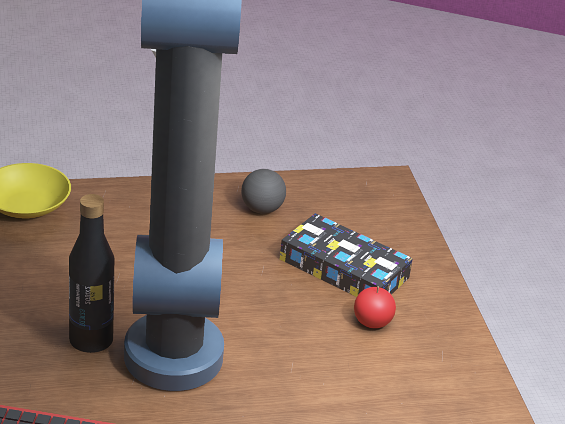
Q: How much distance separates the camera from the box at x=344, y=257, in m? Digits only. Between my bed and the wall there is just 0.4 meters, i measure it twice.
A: 2
